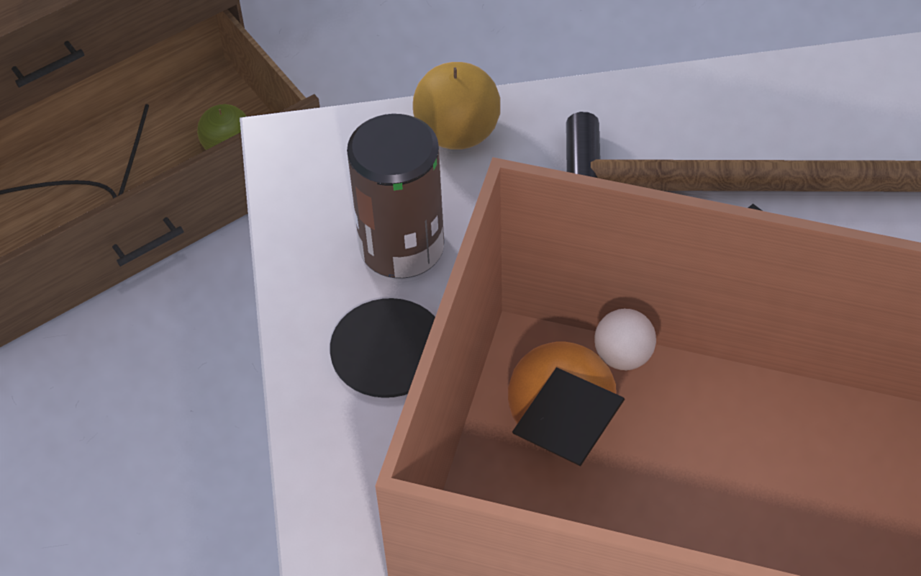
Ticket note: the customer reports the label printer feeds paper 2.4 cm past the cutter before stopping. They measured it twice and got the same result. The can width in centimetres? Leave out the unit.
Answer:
6.4
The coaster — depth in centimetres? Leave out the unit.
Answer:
121.3
